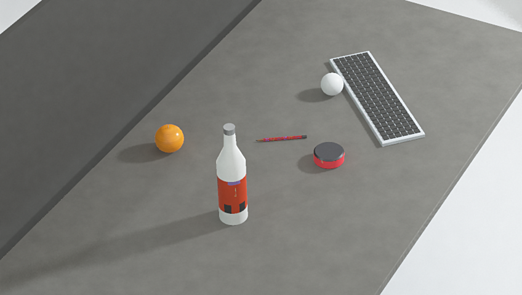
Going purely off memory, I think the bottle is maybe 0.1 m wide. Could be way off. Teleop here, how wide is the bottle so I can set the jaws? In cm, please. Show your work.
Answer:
Distance: about 357.9 cm
Opposite edges: (216, 174), (245, 173)
Size in the image = sqrt((245 - 216)^2 + (174 - 173)^2) = 29 px
Focal length: about 1390 px
Actual size = distance * size in the image / focal length = 357.9 * 29 / 1390 = 7.5 cm
